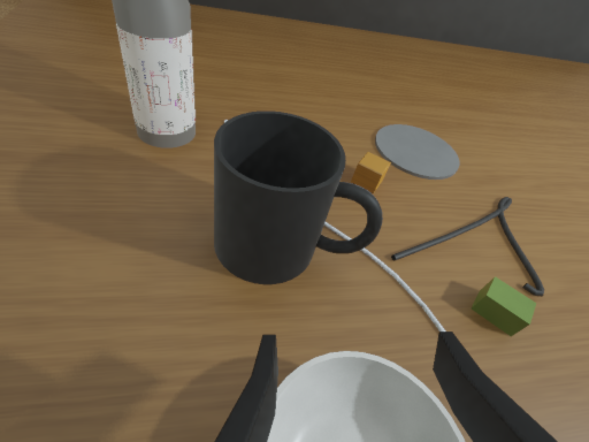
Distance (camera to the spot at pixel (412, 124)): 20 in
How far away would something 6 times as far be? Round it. It works out to 120 in.
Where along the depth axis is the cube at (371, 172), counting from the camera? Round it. The depth of the cube at (371, 172) is 14 in.
